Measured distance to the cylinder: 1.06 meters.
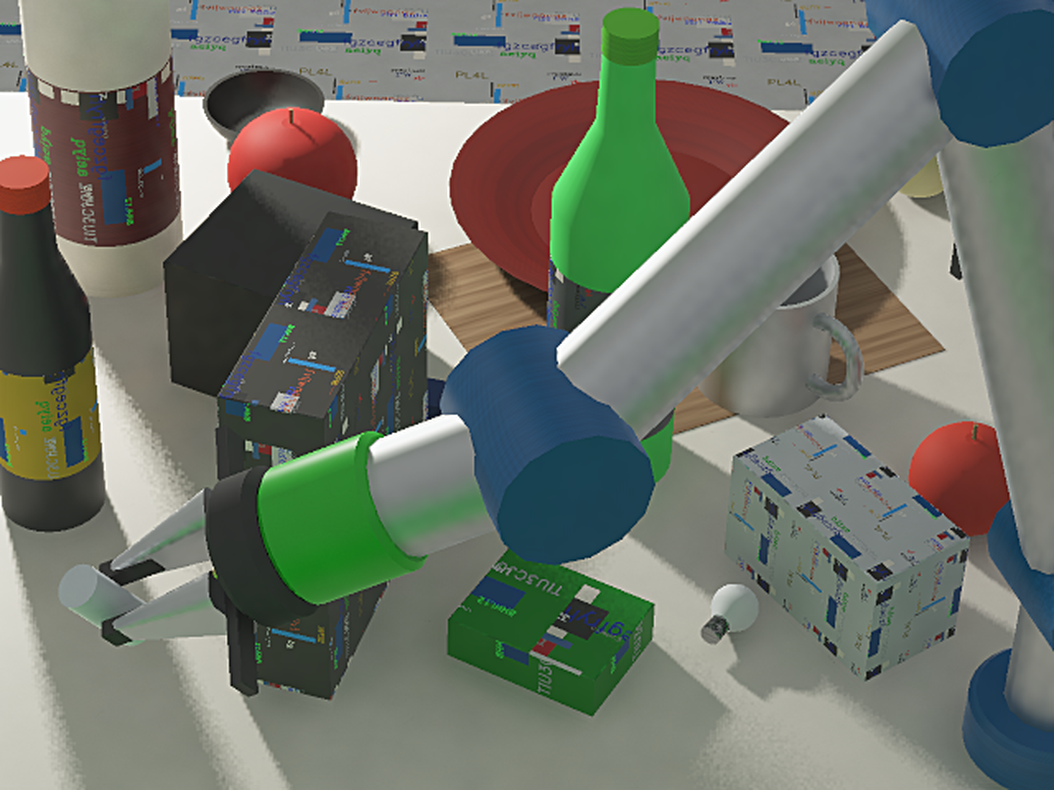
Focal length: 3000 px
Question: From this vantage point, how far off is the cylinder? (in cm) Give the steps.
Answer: Depth ≈ 106.0 cm (as stated)
So the depth is 106.0 cm.
